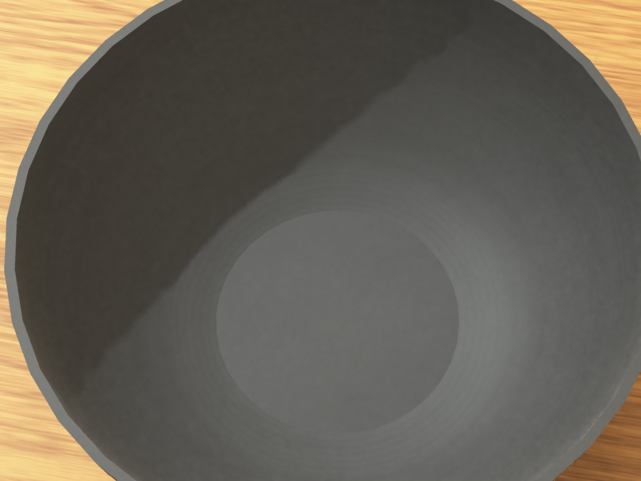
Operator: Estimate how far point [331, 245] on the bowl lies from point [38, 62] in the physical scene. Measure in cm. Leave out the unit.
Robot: 12.1
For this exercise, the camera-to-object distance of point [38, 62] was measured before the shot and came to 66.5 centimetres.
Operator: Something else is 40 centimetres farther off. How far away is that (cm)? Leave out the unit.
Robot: 106.5
